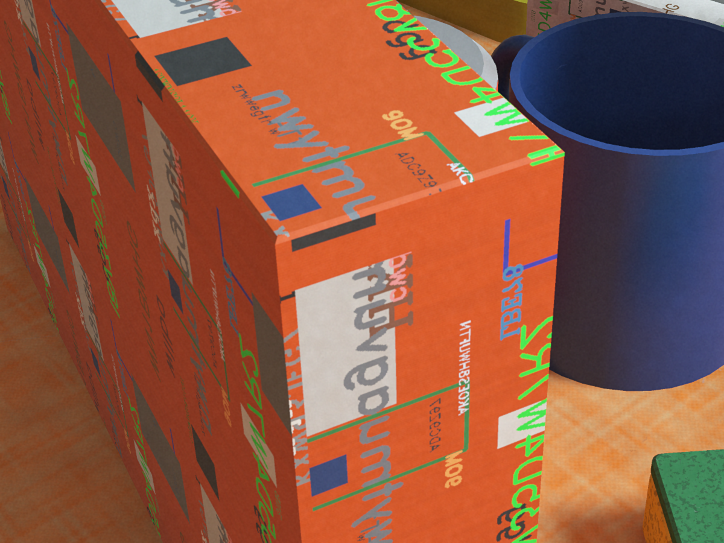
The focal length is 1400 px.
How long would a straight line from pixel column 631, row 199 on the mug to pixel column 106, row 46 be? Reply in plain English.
The segment joining pixel column 631, row 199 on the mug and pixel column 106, row 46 has a length of 19.1 centimeters.
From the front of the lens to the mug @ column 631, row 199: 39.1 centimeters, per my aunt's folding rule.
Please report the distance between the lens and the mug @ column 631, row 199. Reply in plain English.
The scene depth at the mug @ column 631, row 199 is 39.1 centimeters.
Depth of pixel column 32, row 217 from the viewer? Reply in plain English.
The distance from the camera to pixel column 32, row 217 is 43.6 centimeters.
